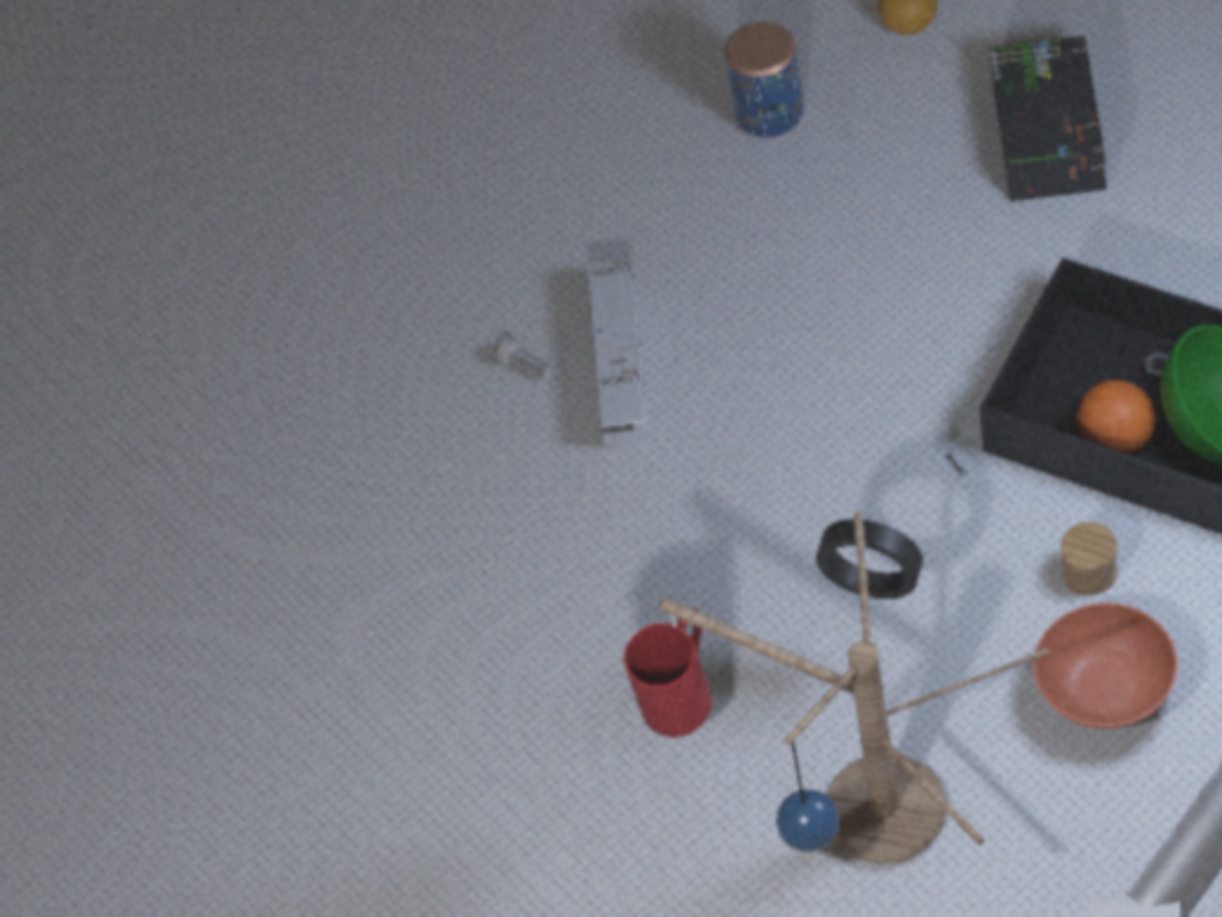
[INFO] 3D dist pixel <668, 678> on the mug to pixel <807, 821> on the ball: 0.2 meters
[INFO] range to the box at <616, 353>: 4.1 meters
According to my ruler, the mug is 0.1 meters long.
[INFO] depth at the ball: 3.4 meters
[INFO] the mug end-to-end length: 0.1 meters
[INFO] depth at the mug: 3.5 meters
